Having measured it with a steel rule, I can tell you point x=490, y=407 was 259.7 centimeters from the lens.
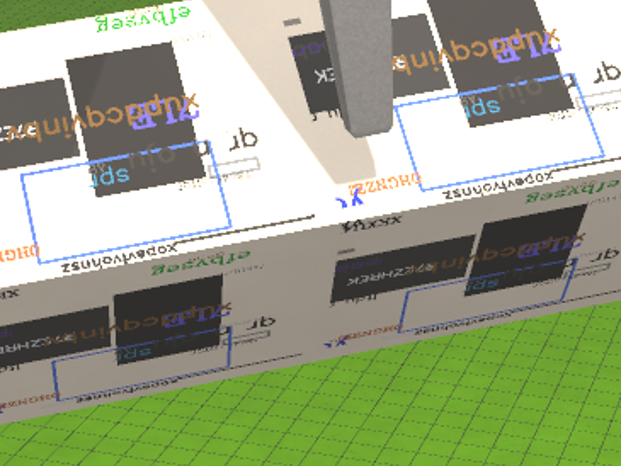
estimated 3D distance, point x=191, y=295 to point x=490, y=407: 214.4 centimeters
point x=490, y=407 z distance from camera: 259.7 centimeters
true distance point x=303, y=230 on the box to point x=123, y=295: 4.6 centimeters
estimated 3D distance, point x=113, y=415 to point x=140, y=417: 3.6 centimeters
